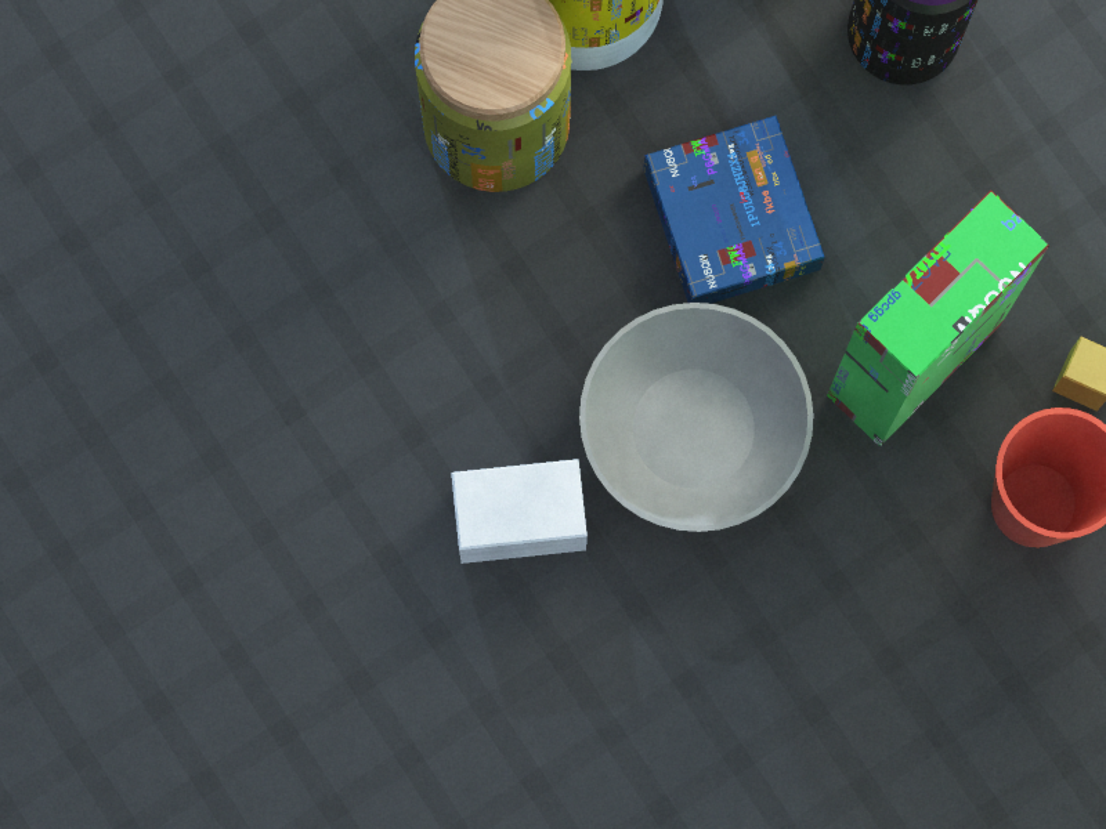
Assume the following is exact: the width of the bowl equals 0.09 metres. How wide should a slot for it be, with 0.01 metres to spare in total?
Going by the figure you gave, it's 0.1 metres.
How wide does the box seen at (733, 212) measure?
0.06 metres
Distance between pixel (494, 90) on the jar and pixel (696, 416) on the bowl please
0.16 metres
